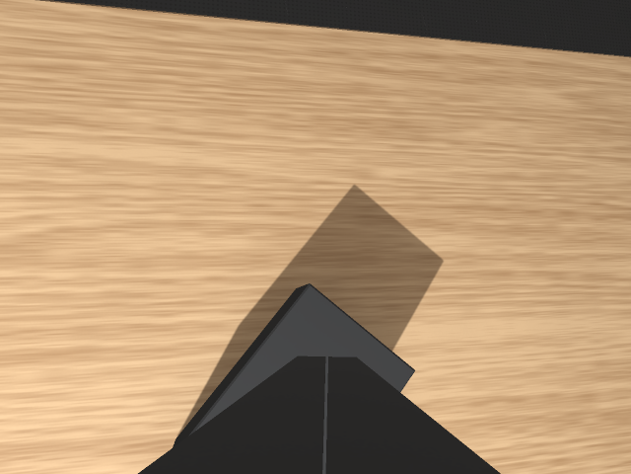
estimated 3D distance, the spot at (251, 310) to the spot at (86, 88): 13.2 cm
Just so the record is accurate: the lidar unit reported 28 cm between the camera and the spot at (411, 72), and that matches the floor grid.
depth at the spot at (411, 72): 28 cm
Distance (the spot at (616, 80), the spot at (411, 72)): 14.1 cm
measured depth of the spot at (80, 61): 24.6 cm
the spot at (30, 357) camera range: 22.2 cm
